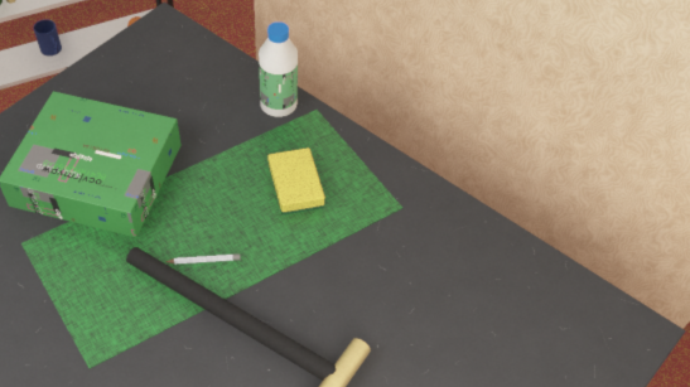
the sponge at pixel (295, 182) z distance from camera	45.4 in
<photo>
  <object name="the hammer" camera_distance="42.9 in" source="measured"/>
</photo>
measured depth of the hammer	42.9 in
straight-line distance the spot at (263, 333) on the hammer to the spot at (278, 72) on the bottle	16.8 in
